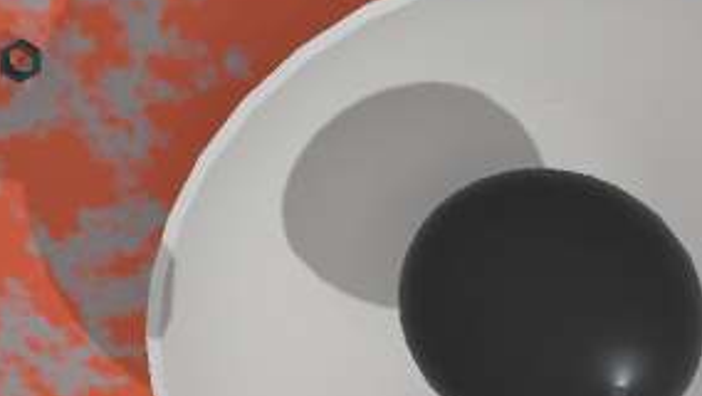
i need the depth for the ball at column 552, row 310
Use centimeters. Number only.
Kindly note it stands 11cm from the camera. 11
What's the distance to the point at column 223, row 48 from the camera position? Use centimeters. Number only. 13
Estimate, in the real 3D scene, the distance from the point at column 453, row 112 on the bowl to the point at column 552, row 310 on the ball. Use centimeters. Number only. 4.7
